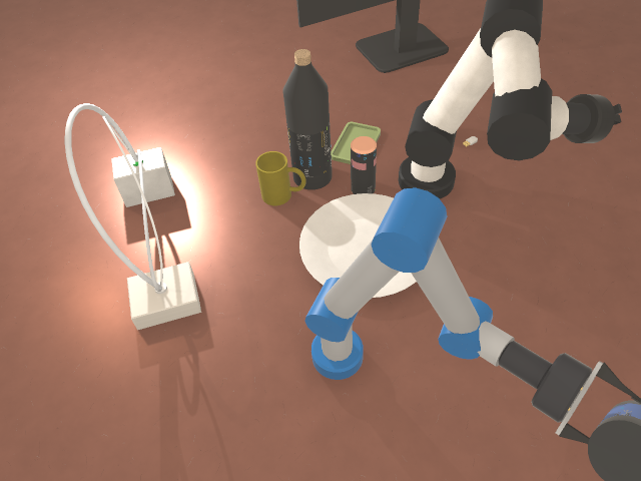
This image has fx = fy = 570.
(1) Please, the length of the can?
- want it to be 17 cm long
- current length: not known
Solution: 12.3 cm
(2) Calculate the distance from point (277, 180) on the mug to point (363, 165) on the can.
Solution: 17.8 cm
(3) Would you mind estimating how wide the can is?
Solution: 5.1 cm
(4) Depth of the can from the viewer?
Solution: 115.9 cm
